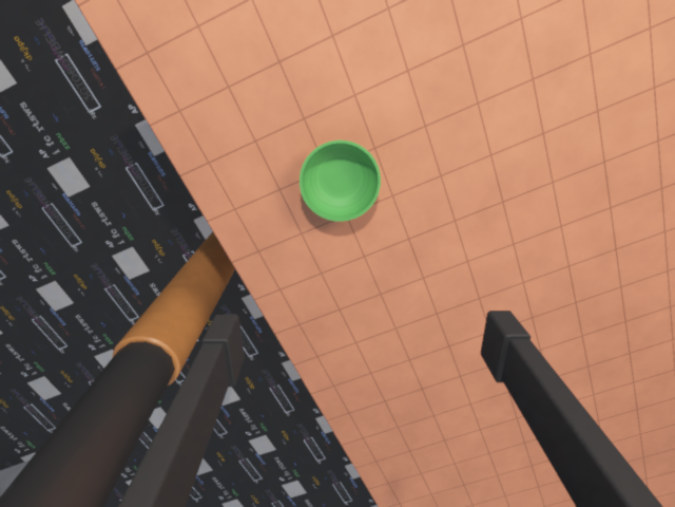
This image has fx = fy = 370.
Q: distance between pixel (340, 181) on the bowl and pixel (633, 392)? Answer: 555 millimeters
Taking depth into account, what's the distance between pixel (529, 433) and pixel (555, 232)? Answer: 347 millimeters
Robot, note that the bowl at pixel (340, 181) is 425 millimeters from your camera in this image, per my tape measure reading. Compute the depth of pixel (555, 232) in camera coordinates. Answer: 460 millimeters
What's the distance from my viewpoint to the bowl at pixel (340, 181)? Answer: 425 millimeters
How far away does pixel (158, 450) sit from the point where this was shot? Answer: 87 millimeters
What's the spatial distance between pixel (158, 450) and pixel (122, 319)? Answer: 1423 millimeters
